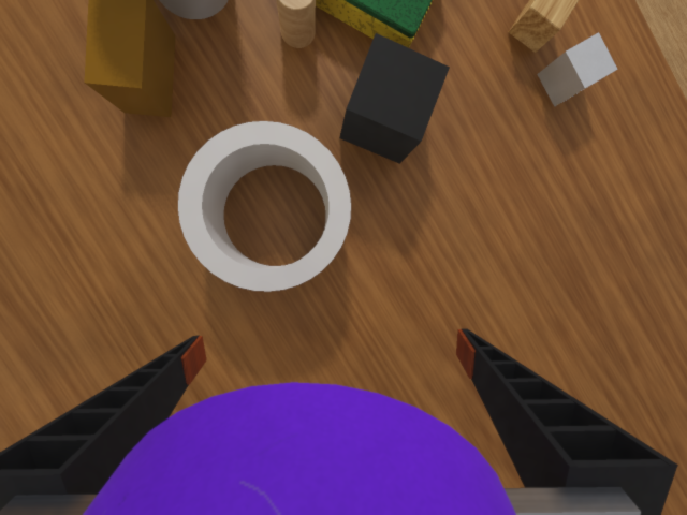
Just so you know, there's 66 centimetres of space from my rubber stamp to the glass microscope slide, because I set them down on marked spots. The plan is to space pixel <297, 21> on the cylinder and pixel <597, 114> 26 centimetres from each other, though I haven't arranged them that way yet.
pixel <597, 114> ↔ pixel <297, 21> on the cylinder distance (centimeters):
25
